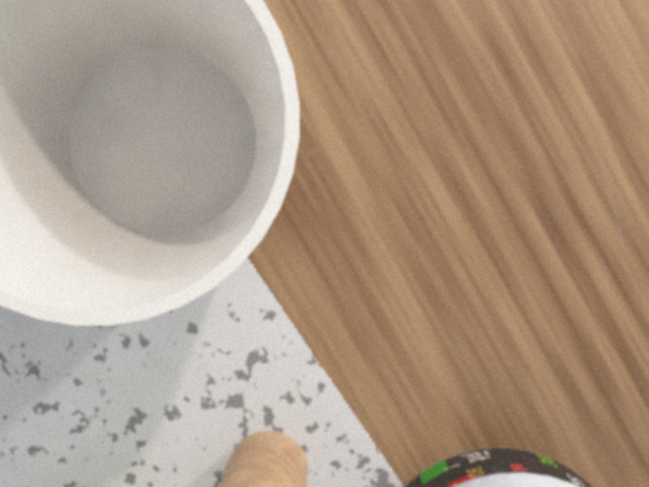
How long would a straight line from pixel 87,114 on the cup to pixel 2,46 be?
Around 52 mm, point to point.
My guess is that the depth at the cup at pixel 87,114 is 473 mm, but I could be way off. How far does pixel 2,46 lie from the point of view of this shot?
That's 229 mm.
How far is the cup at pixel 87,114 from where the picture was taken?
Around 279 mm.
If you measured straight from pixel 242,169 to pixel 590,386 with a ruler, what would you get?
About 133 mm, straight-line.
